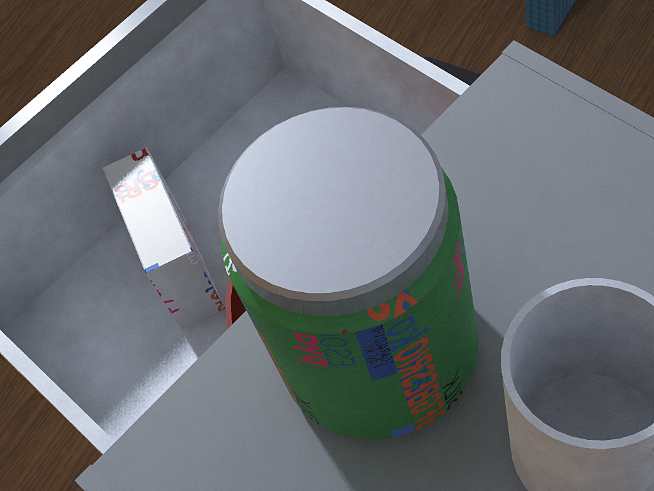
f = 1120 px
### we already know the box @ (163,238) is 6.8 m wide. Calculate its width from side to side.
6.8 m can't be right. It looks like about 0.032 m.

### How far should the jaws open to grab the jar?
Approx. 0.085 m.

